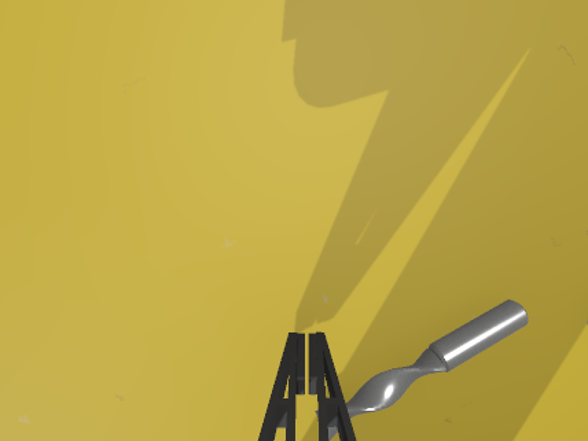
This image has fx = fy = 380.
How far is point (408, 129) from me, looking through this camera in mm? 124 mm
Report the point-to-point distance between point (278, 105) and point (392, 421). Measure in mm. 121 mm
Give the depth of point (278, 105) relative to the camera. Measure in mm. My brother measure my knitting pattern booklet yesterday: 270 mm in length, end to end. 112 mm
